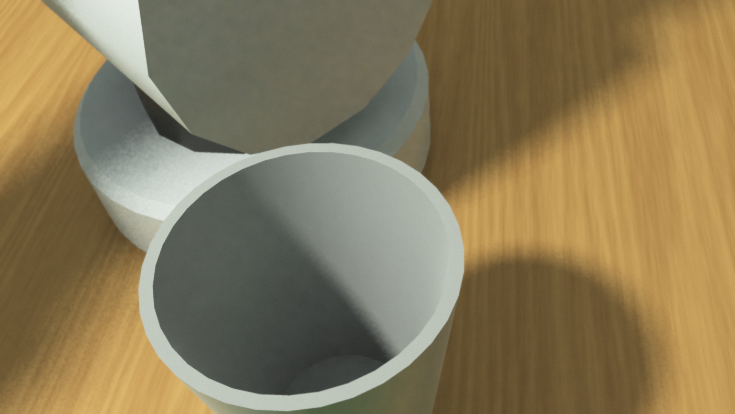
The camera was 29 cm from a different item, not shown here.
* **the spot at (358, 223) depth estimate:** 18 cm
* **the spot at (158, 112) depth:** 24 cm
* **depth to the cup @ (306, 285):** 20 cm
